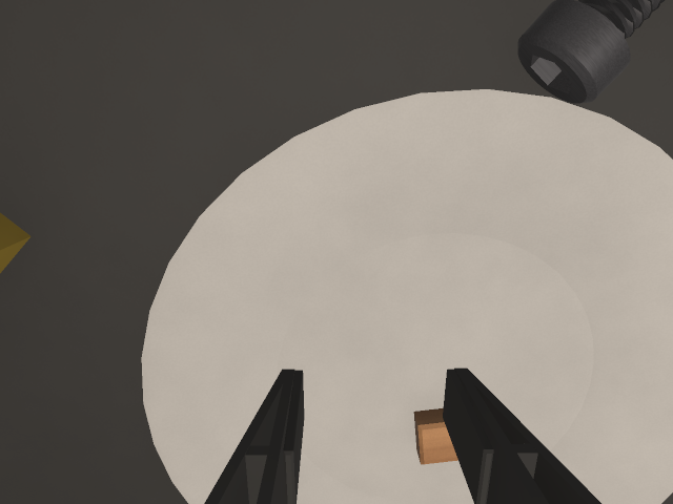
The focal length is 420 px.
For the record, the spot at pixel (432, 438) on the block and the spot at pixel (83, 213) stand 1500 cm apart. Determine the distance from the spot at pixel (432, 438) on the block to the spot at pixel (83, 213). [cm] That 1500 cm doesn't fit this picture. I'd estimate 17.1 cm.
